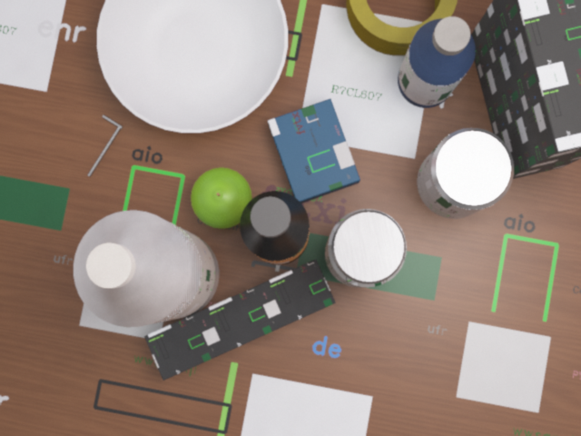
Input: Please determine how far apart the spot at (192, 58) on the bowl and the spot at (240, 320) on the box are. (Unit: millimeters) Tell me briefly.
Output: 273 mm
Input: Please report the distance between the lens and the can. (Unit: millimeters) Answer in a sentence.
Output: The depth is 800 mm.
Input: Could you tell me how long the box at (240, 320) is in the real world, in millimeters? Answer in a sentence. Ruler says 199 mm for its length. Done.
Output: It's 199 mm, as stated.
